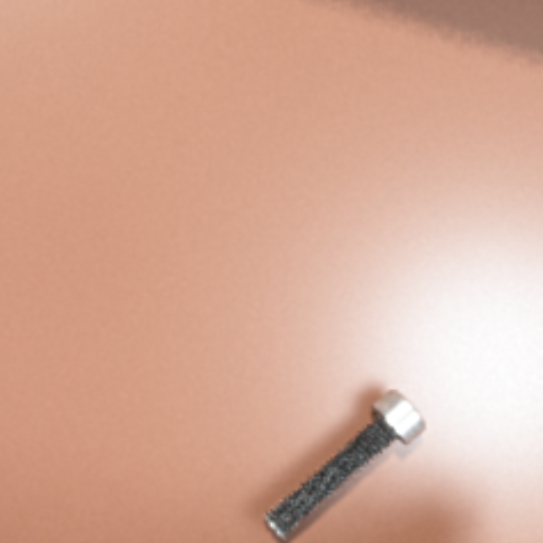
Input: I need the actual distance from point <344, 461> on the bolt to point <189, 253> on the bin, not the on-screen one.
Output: roughly 44 mm
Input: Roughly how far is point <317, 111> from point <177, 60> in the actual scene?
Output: roughly 24 mm
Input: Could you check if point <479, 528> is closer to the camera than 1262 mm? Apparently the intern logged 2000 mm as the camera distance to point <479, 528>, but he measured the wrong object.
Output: yes
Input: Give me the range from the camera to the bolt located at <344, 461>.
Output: roughly 152 mm
